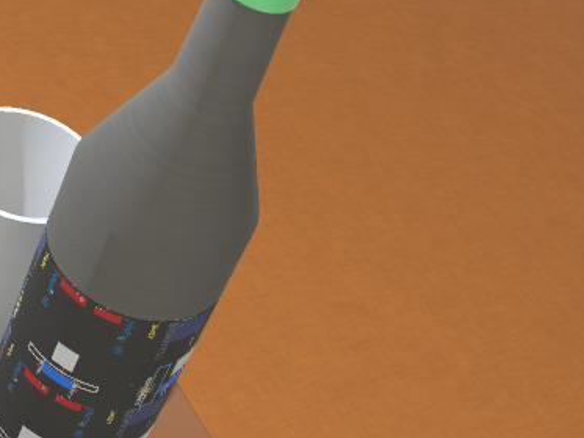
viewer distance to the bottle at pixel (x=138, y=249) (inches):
19.8
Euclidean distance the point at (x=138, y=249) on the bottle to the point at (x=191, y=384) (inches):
42.9
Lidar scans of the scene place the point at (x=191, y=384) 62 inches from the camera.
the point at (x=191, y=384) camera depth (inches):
62
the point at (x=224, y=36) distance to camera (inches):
18.3
